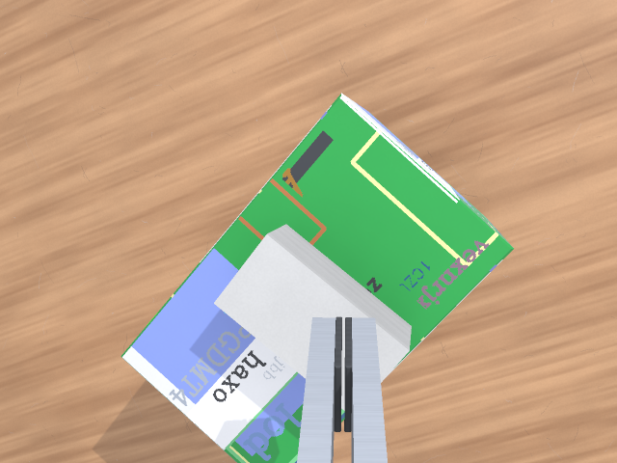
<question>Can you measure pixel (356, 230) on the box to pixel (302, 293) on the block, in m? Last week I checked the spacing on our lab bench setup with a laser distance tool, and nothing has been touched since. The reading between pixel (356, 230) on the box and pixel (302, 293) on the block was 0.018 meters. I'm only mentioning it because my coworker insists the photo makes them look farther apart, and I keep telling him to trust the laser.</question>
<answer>0.018 meters.</answer>
